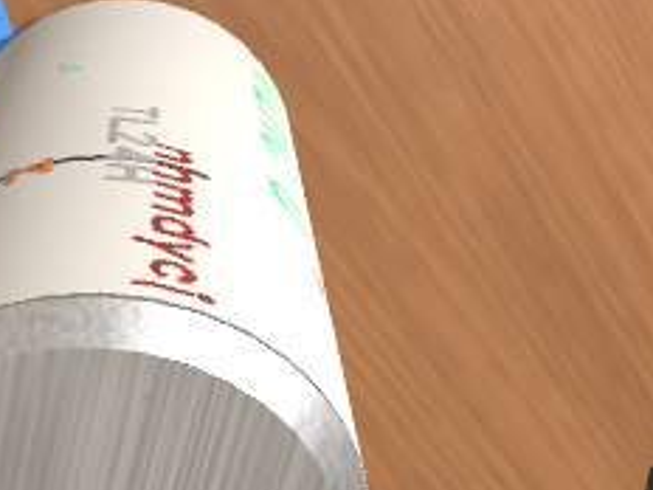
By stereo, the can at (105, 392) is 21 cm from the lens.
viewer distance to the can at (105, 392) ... 21 cm
